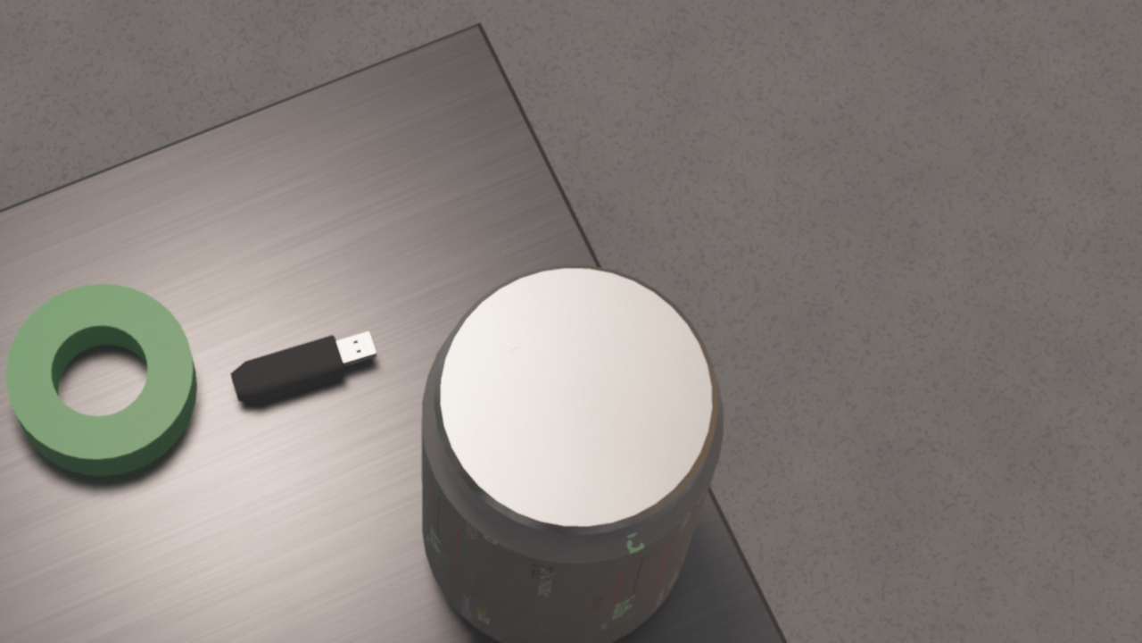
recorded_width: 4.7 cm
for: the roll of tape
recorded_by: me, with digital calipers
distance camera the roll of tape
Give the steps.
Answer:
Physical size ≈ 4.7 cm (given)
Opposite edges: (12, 404), (191, 355)
Size in the image = √((191 − 12)² + (404 − 355)²) = 186 px
Focal length ≈ 2670 px
Distance from the camera = focal length × physical size ÷ size in the image = 2670 × 4.7 ÷ 186 = 67.5 cm
